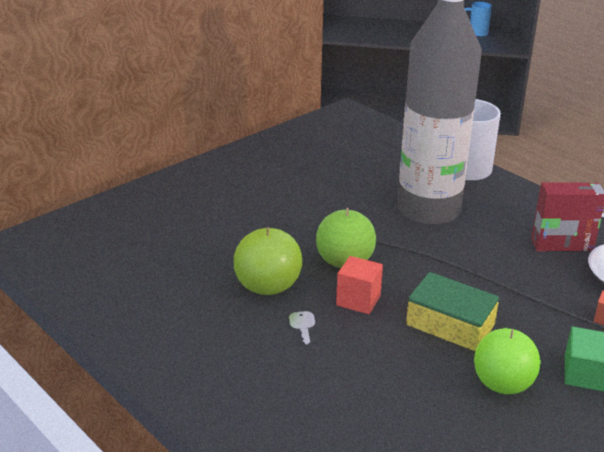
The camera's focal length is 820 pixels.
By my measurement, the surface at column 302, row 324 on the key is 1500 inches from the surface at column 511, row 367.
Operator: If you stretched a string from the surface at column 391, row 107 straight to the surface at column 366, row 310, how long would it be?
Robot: 86.7 inches
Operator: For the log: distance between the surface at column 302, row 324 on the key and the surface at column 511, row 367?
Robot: I think there's been a mix-up: it looks like 9.2 inches, not 1500 inches.
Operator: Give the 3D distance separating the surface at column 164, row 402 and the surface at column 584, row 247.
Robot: 21.7 inches
